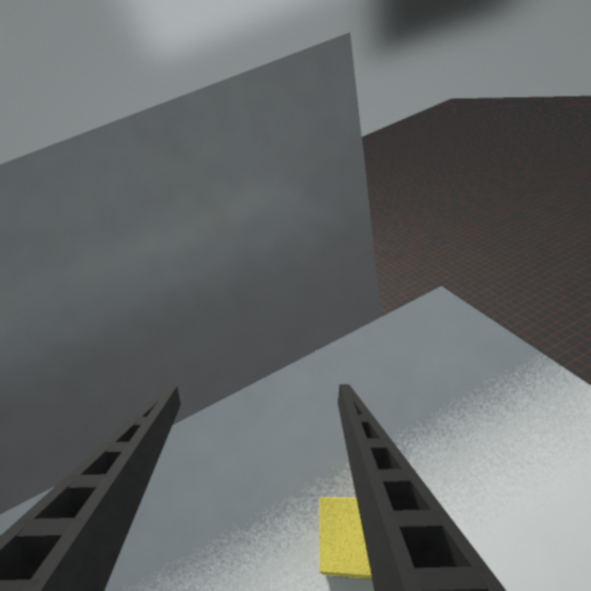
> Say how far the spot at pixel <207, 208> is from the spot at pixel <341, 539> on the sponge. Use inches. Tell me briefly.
Estimated: 21.4 in.
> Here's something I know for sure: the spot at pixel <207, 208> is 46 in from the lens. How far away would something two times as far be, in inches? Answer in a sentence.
That would be 92 in.
